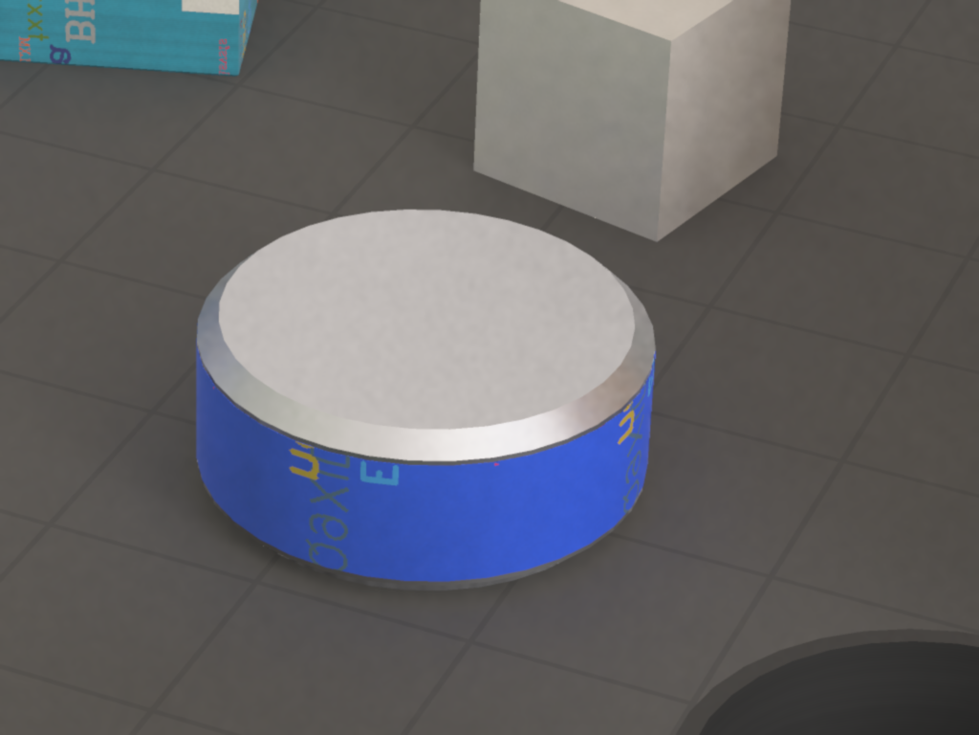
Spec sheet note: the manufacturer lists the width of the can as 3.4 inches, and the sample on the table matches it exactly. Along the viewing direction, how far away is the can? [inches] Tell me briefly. Depth: 28.5 inches.
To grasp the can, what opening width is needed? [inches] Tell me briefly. According to the information above, 3.4 inches.
